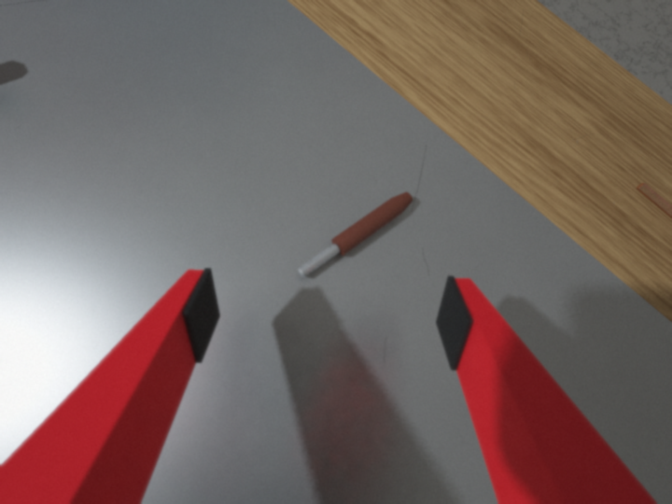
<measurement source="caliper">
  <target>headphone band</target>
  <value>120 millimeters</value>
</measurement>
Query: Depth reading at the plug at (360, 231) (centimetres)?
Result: Approximately 13.7 cm.
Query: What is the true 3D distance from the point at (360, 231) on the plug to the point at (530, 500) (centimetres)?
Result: Approximately 9.6 cm.
